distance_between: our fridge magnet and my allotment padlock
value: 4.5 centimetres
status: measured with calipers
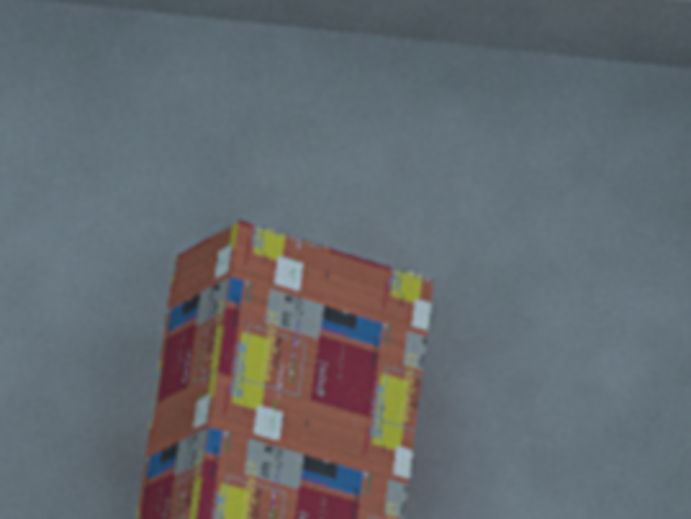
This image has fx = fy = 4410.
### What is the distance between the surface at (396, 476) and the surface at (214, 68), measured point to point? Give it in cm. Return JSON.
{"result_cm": 23}

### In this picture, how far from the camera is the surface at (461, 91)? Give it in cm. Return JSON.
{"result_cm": 195}

